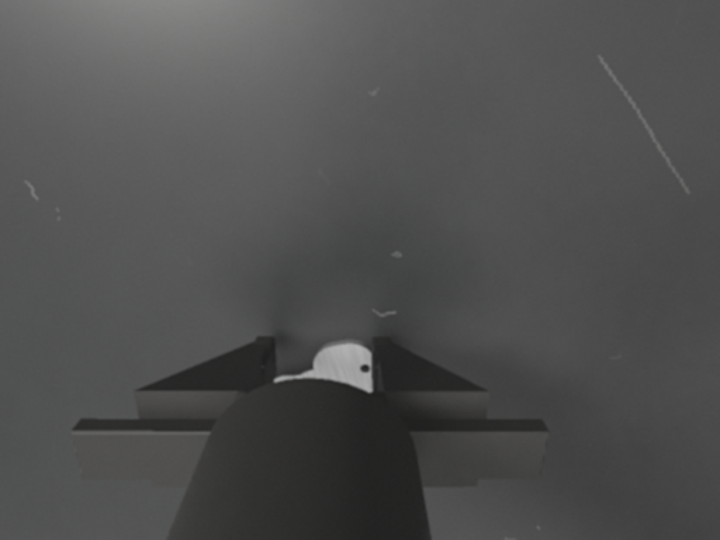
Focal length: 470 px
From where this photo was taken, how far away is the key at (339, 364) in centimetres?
17.9cm
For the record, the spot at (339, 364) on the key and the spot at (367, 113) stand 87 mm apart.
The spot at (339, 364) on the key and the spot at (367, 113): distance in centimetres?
8.7cm
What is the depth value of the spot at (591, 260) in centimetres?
14.8cm
